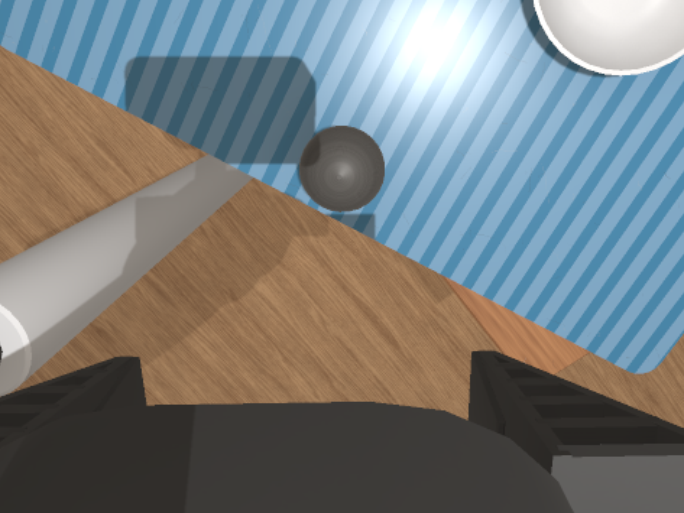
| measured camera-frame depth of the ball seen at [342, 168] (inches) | 14 |
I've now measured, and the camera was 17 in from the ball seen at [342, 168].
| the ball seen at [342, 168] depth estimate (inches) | 17 |
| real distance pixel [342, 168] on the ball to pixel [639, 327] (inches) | 12 |
